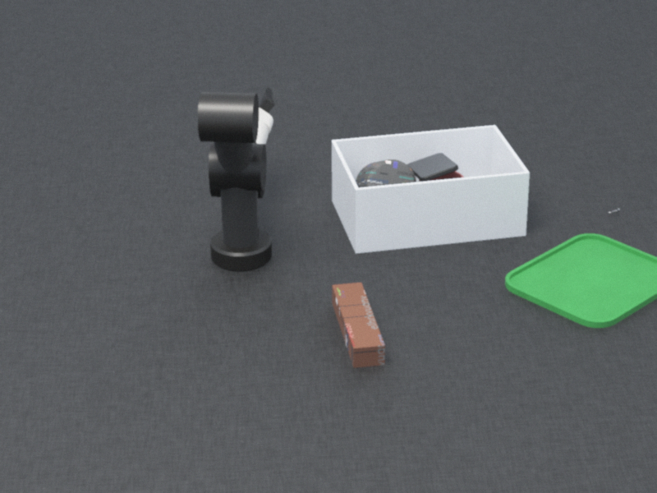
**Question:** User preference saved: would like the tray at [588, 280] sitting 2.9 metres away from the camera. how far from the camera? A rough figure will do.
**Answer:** The tray at [588, 280] sits about 2.6 metres away.

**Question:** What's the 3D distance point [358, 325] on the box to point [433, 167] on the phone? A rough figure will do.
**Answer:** That's roughly 0.4 metres.

